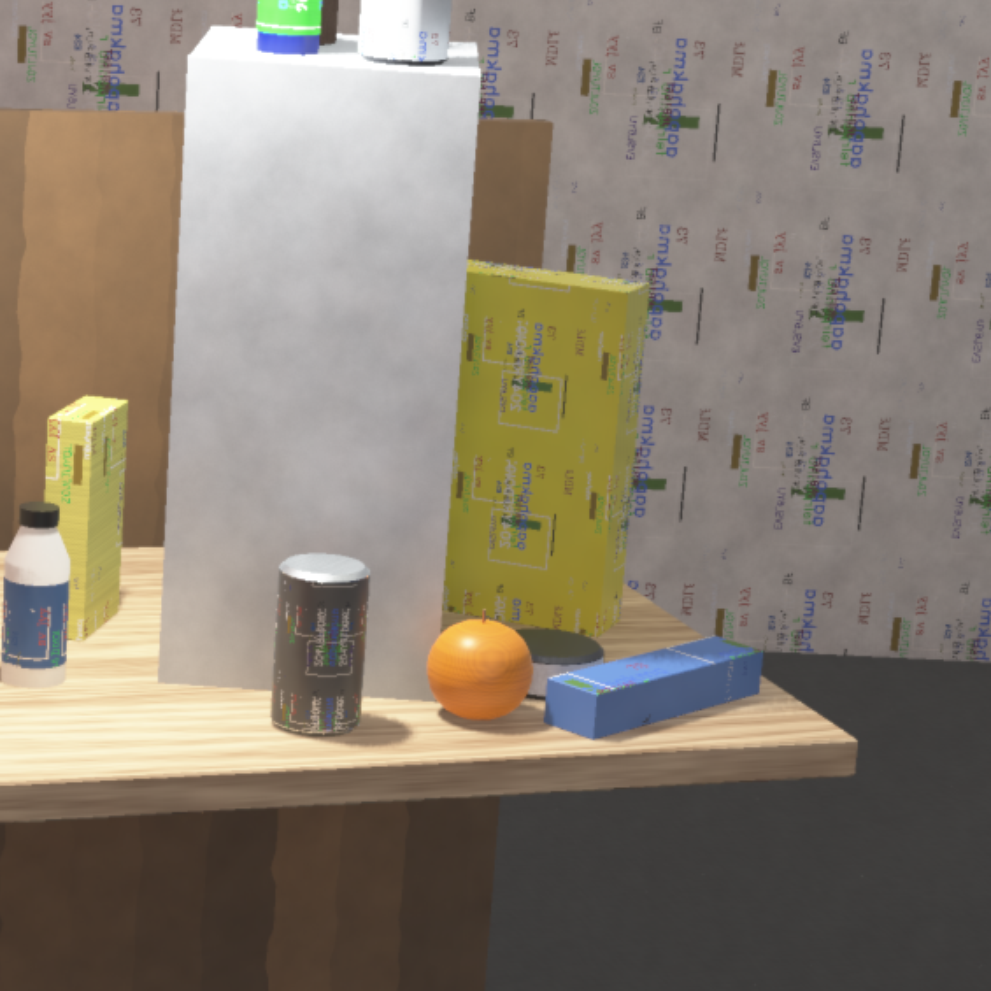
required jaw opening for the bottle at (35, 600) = 0.05 m
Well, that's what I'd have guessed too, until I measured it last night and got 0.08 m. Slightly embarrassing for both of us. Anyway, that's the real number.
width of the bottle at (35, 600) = 0.08 m
